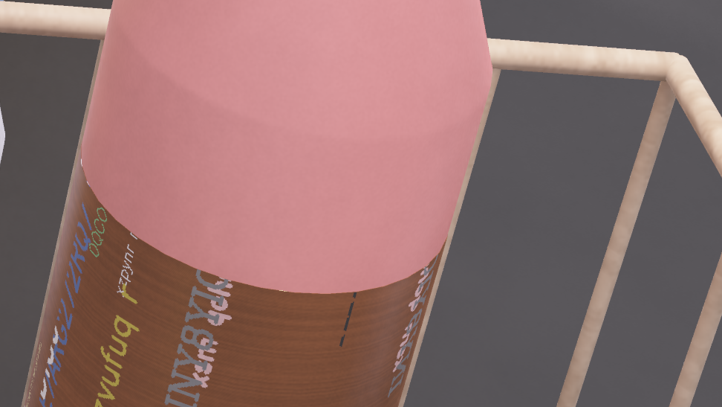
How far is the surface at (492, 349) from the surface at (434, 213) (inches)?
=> Around 10.5 in.
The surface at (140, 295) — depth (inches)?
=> Around 25.6 in.
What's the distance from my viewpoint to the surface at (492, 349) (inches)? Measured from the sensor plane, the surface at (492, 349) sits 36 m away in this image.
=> It looks closer to 36 in, so I'd double-check that 36 m.
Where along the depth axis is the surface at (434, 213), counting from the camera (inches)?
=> Around 25.6 in.
